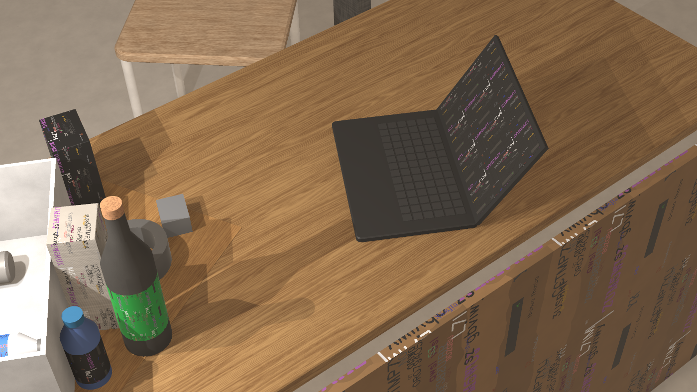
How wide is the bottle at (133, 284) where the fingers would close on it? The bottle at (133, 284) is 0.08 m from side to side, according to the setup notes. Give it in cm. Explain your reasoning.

True size = 8.0 cm (your figure)
There's nothing to calculate: the width is 8.0 cm.
